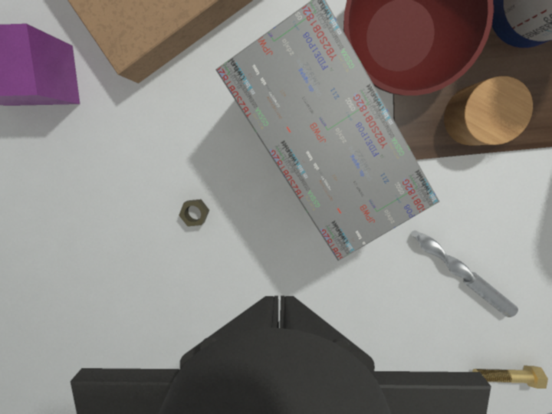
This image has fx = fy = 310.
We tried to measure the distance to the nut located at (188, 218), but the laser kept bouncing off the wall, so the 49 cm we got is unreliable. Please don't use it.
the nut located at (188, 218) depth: 24.6 cm.
